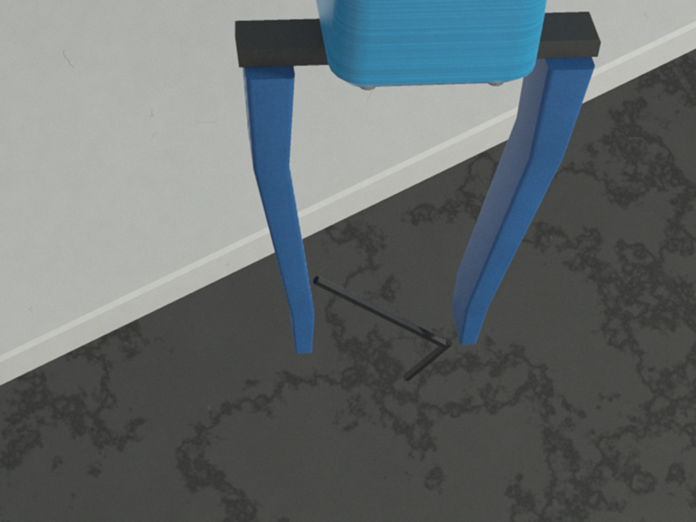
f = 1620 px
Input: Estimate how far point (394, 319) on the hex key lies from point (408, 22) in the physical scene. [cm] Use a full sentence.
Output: The 3D distance between point (394, 319) on the hex key and point (408, 22) comes to 14.1cm.
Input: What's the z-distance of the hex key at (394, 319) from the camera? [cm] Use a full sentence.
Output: In camera coordinates, the hex key at (394, 319) has a depth of 51.8cm.
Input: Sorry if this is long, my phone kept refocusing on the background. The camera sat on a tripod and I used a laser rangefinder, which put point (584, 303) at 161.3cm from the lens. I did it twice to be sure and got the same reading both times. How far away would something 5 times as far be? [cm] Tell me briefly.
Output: Going by the figure you gave, it's 806.5cm.
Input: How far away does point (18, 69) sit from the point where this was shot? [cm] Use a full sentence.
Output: Seen from the camera, point (18, 69) lies at a depth of 73cm.
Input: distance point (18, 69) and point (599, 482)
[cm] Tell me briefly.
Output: As the crow flies, point (18, 69) to point (599, 482) is 95.5cm.
